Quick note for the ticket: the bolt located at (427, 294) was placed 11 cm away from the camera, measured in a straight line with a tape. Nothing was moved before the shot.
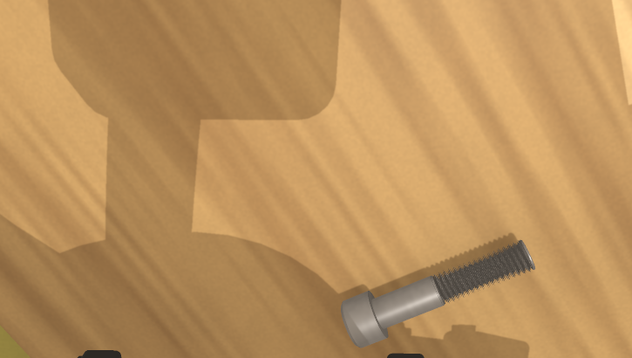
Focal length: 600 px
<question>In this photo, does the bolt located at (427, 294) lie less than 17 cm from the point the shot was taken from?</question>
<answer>yes</answer>
